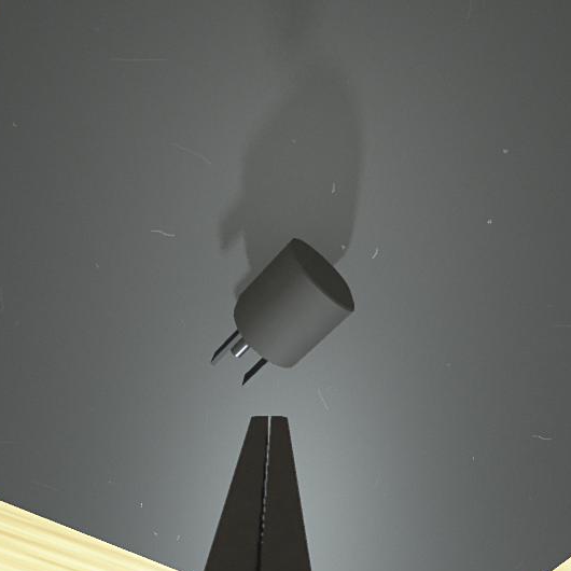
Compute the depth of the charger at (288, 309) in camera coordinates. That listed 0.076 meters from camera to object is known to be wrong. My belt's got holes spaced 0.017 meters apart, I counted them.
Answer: Approximately 0.098 meters.
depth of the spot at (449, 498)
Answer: About 0.167 meters.
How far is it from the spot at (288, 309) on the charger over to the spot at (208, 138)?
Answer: They're about 0.06 meters apart.
